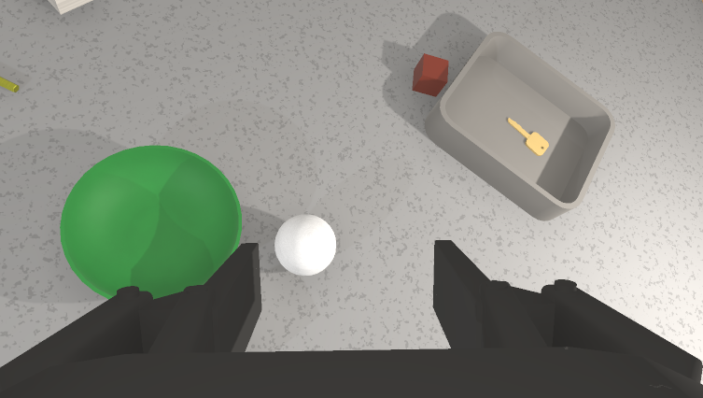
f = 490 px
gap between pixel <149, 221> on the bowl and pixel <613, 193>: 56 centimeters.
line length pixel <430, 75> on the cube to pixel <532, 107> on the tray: 16.1 centimeters.
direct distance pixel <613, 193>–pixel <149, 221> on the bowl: 56 centimeters.
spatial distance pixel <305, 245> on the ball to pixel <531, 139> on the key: 34.7 centimeters.
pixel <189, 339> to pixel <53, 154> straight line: 45.8 centimeters.
